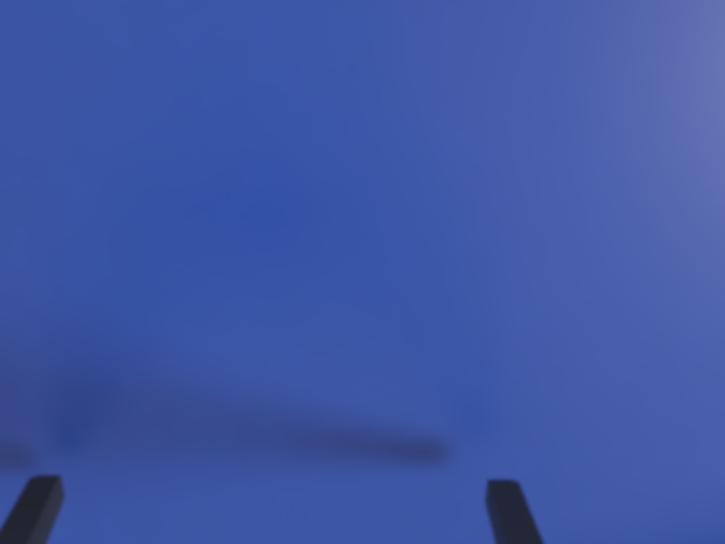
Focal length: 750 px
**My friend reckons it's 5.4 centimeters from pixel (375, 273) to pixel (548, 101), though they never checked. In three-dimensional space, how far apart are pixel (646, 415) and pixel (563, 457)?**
About 1.9 centimeters apart.

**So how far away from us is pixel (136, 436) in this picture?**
I'd say 15.6 centimeters.

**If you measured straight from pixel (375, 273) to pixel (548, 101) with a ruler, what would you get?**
About 4.3 centimeters.

